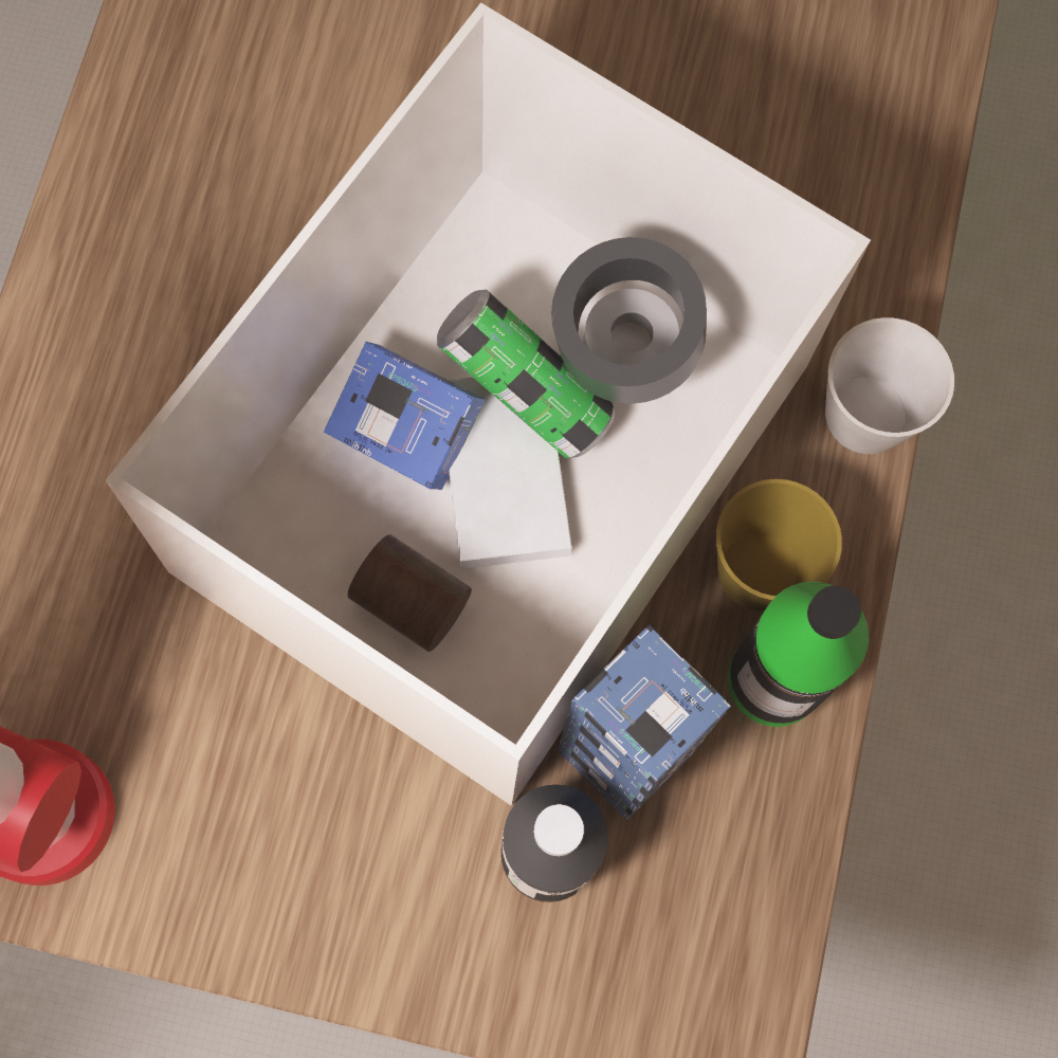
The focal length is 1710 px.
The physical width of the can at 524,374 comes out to 0.05 m.
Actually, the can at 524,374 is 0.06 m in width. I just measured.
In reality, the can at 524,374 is 0.06 m wide.
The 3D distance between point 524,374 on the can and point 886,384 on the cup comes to 0.33 m.
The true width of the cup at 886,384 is 0.11 m.
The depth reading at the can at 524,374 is 1.4 m.
